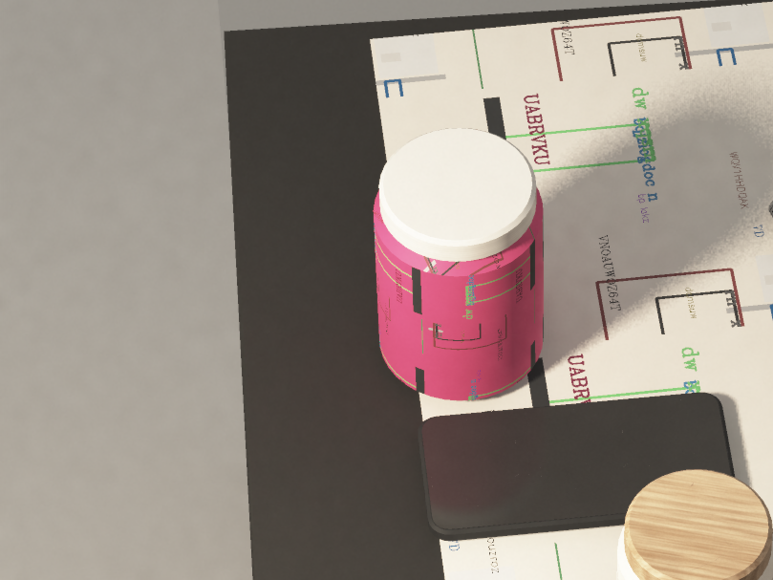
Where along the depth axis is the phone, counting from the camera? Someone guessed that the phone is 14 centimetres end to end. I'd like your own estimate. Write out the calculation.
Real size ≈ 14.8 cm
Endpoints: (422, 480), (730, 452)
Size in the image = √((730 - 422)² + (480 - 452)²) = 309 px
Focal length ≈ 4350 px
Distance = focal length · real size / size in the image = 4350 · 14.8 / 309 = 208.3 cm
